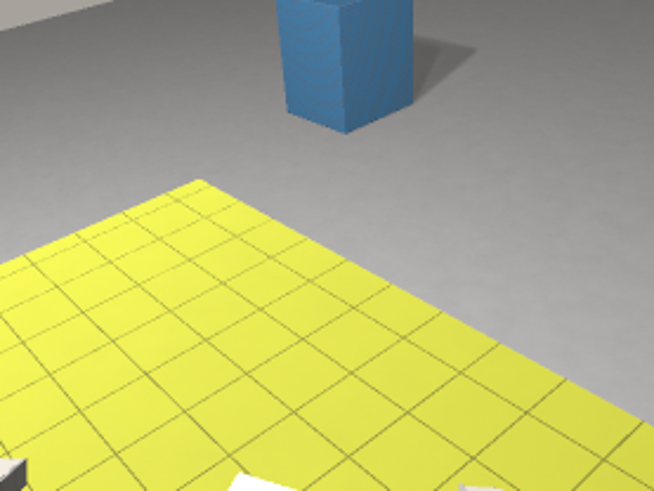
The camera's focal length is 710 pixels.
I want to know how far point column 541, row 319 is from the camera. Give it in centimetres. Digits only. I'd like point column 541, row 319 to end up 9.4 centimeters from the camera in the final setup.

164.1

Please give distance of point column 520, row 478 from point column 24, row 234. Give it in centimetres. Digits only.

205.1

